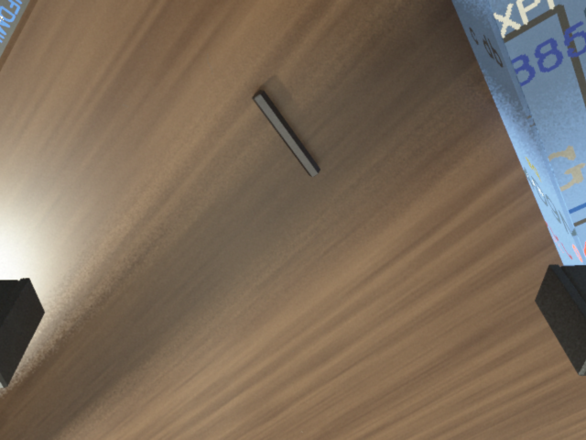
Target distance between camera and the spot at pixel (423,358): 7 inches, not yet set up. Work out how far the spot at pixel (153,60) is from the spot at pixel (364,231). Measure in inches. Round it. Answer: 4
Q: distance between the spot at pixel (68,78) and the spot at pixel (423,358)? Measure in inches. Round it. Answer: 7
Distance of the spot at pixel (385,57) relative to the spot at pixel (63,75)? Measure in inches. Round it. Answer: 4
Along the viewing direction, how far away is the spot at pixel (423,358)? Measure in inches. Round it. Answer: 9
